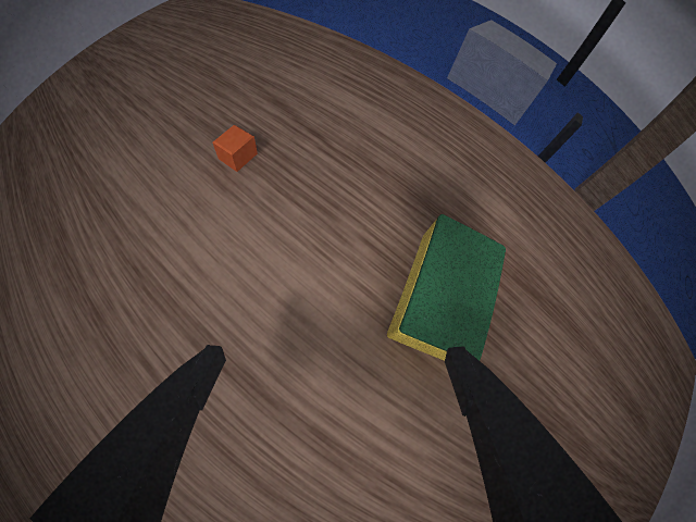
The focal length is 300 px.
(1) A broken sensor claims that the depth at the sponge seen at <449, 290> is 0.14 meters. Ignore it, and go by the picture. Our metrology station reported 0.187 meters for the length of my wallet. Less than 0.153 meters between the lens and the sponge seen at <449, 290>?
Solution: No.
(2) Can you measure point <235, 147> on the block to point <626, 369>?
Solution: About 0.468 meters.
